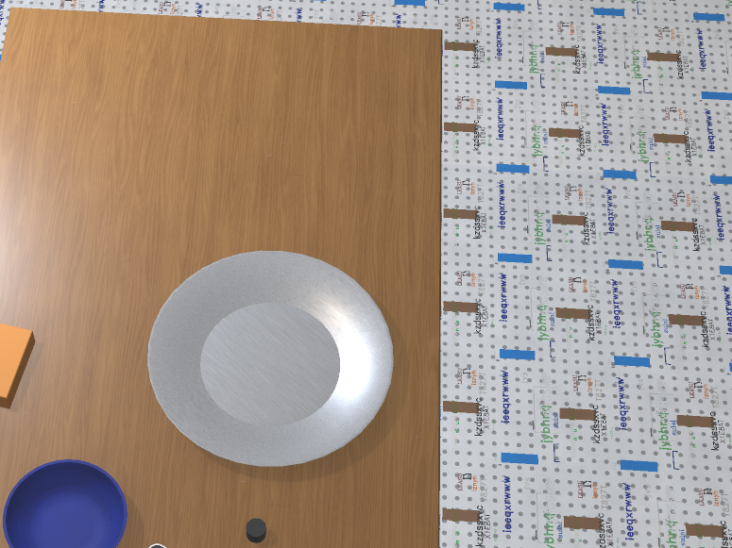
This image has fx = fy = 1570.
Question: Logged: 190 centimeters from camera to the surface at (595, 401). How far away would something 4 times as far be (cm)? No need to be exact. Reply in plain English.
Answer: Going by the figure you gave, it's 760 centimeters.

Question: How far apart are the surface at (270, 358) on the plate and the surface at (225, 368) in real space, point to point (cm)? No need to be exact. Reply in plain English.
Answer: 4 centimeters

